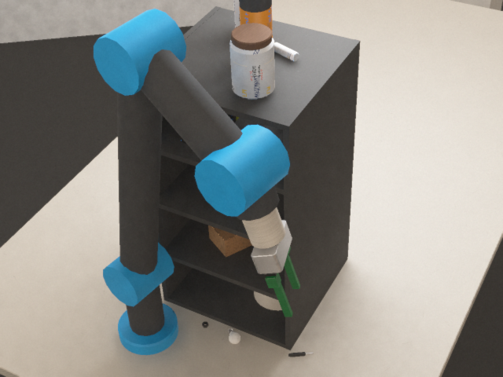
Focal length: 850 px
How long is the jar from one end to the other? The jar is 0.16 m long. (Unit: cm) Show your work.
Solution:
Actual span ≈ 16.0 cm (given)
So the length is 16.0 cm.
